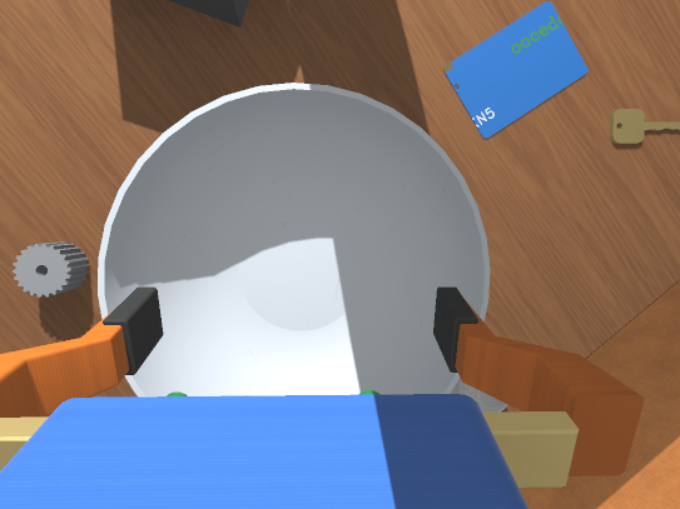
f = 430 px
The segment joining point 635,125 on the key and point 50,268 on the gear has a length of 372 mm.
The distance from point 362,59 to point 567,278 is 200 mm.
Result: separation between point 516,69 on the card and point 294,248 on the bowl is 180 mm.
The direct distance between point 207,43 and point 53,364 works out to 213 mm.
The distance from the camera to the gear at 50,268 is 232 mm.
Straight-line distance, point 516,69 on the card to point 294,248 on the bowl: 180 mm.
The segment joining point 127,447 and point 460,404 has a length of 49 mm.
